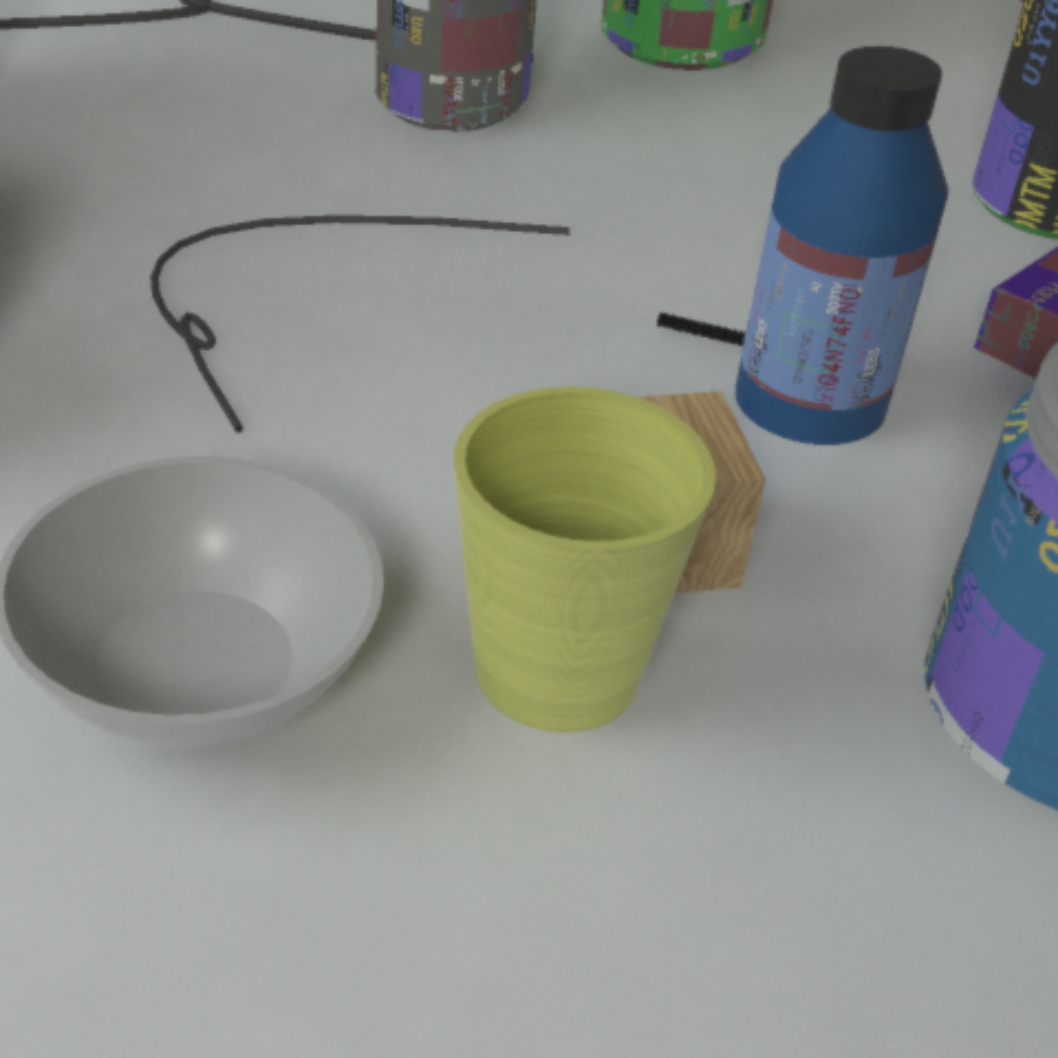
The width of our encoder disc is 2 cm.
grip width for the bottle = 5 cm
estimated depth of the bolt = 58 cm
